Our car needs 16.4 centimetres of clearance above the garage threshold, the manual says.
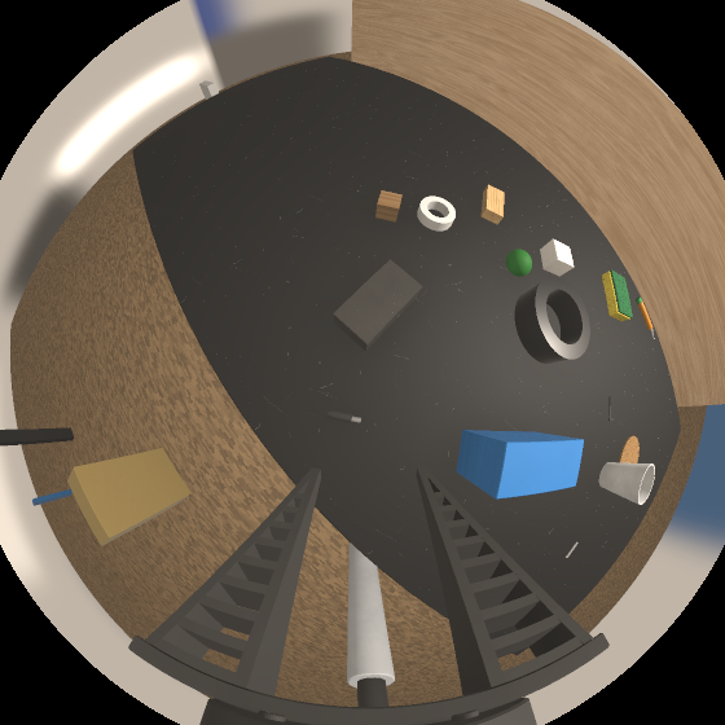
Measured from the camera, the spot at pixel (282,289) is 29.2 centimetres away.
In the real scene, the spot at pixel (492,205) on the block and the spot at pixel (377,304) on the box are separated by 26.5 centimetres, point to point.
